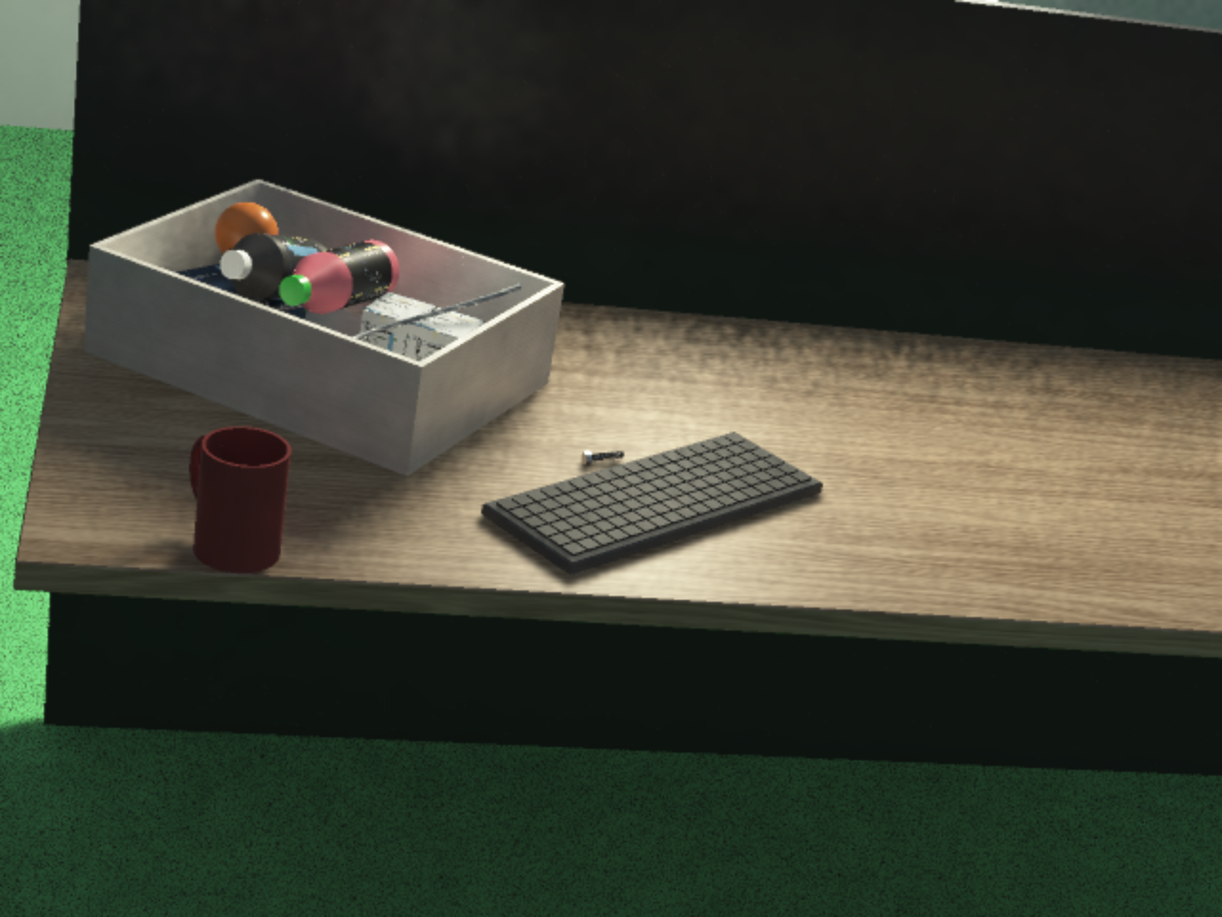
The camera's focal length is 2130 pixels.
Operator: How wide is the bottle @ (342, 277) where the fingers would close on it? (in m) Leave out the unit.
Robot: 0.06
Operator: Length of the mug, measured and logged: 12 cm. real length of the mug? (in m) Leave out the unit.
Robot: 0.12
